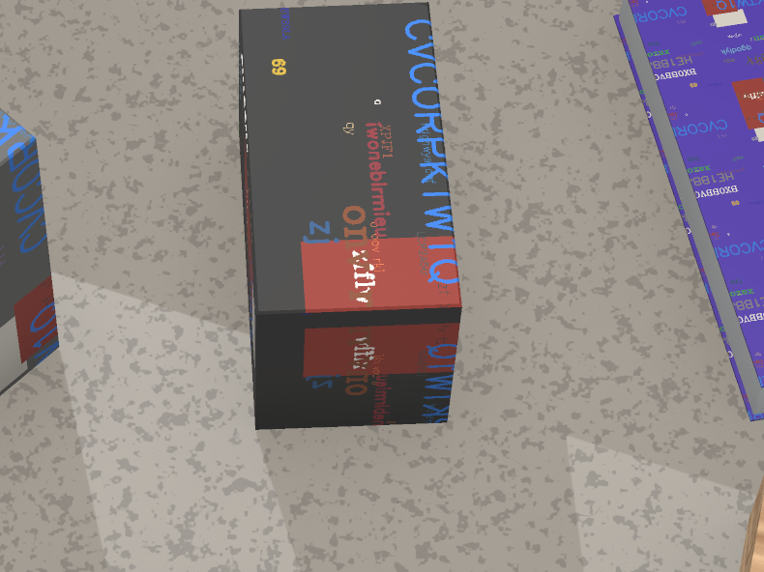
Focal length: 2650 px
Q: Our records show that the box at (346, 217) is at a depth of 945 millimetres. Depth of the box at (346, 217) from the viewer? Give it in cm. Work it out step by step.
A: Distance from the camera ≈ 94.5 cm (given)
So the depth is 94.5 cm.
